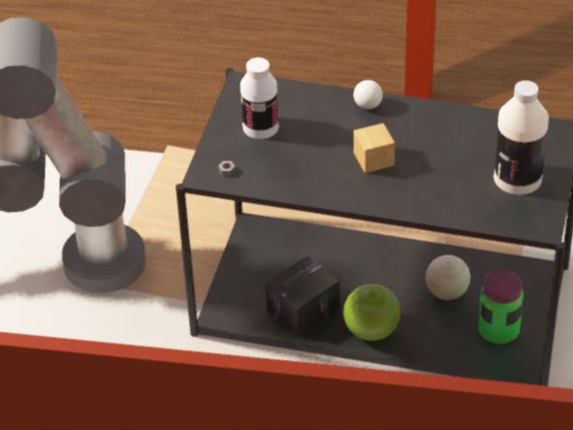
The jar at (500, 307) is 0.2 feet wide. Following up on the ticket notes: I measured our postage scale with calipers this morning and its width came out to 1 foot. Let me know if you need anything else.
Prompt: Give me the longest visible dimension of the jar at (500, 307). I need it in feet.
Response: Roughly 0.4 feet.

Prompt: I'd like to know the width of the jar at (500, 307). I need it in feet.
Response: 0.2 feet.

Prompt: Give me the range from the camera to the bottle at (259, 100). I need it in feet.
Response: Roughly 7.8 feet.

